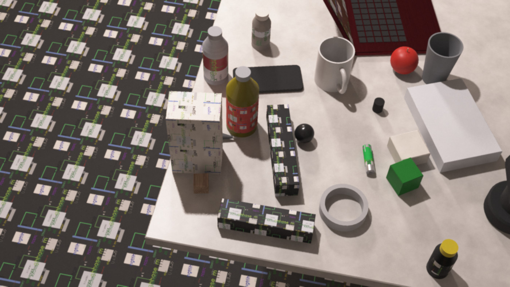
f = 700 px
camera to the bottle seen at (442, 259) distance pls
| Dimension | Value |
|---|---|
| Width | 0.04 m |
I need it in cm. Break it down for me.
Real size = 4.0 cm (your figure)
Endpoints: (432, 253), (453, 264)
Size in the image = √((453 - 432)² + (264 - 253)²) = 24 px
Depth = focal length × real size / size in the image = 700 × 4.0 / 24 = 116.7 cm
